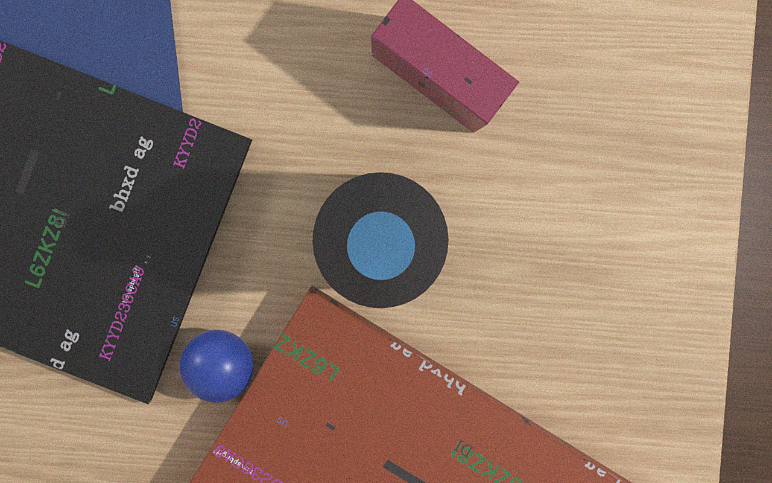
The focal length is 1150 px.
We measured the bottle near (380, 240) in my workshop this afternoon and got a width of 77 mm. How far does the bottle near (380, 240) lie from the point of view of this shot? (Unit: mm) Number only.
596
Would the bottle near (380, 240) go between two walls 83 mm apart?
yes
